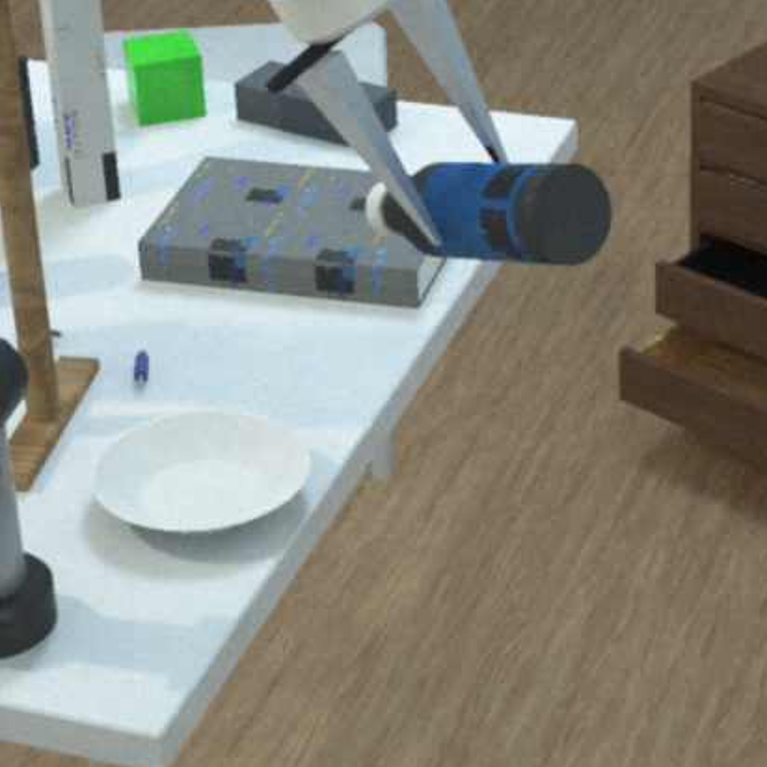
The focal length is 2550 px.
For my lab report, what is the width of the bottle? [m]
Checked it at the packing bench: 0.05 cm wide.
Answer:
About 0.05 m, going by the photo. Is 0.05 cm a typo?
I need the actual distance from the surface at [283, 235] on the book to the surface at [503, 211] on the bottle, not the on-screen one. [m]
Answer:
Somewhere around 0.67 m.
